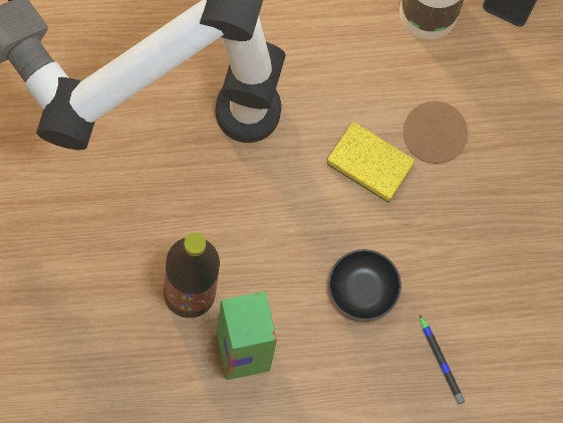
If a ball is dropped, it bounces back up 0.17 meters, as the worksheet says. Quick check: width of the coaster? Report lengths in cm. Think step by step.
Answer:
Distance from the camera ≈ 548.4 cm
Opposite edges: (403, 132), (467, 132)
Size in pixels = 467 − 403 = 64 px
Focal length ≈ 3710 px
True size = distance from the camera × size in pixels ÷ focal length = 548.4 × 64 ÷ 3710 = 9.5 cm
